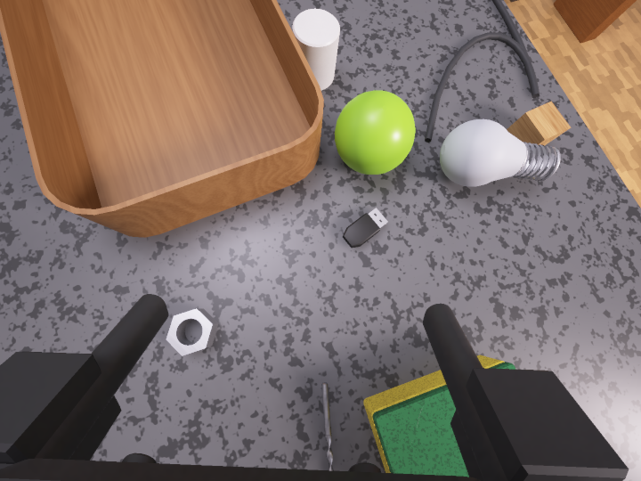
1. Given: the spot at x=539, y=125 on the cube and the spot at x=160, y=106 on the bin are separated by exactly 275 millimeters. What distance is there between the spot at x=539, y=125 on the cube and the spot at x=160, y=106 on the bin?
275 millimeters, going by the figure you gave.
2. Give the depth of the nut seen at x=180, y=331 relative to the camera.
173 millimeters.
